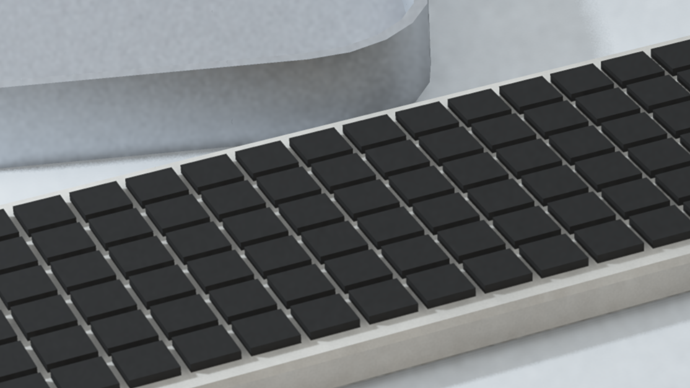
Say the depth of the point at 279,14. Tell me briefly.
Roughly 117.1 centimetres from the viewpoint.
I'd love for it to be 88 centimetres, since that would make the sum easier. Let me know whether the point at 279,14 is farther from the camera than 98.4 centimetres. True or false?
True.
